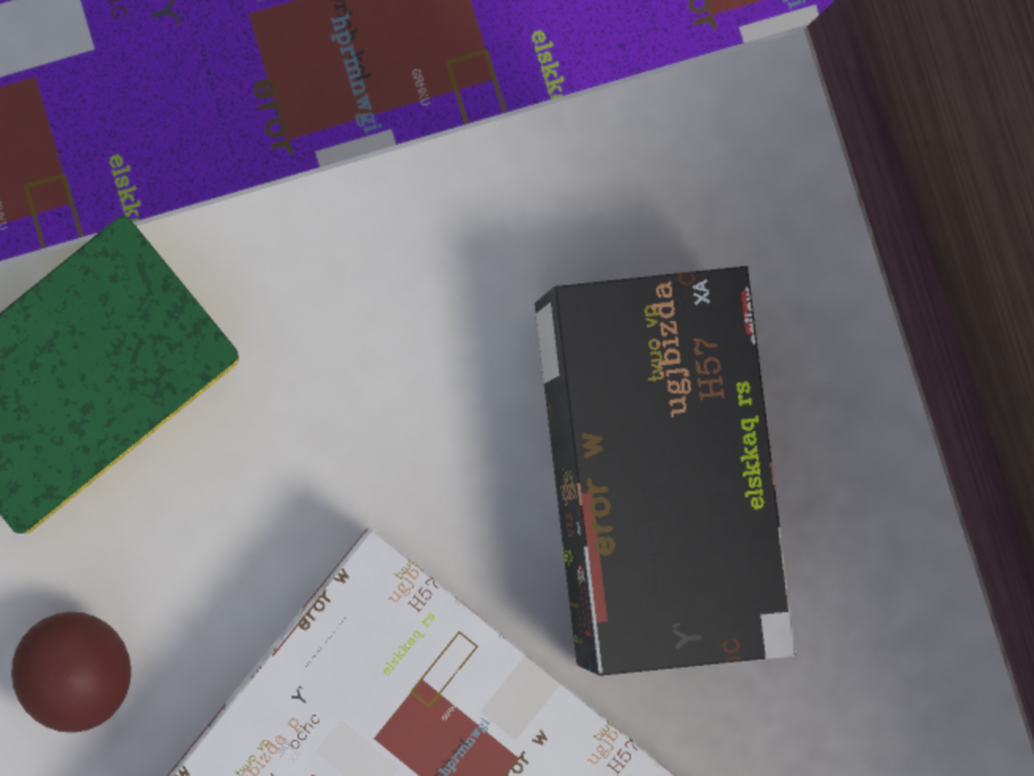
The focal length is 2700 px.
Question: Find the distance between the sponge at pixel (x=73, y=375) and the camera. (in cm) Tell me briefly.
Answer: The camera is 96.2 cm from the sponge at pixel (x=73, y=375).

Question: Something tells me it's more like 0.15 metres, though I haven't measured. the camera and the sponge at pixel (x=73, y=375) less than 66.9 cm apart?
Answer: no

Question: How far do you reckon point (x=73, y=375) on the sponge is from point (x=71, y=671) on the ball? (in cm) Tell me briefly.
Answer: Looks like 10.5 cm.

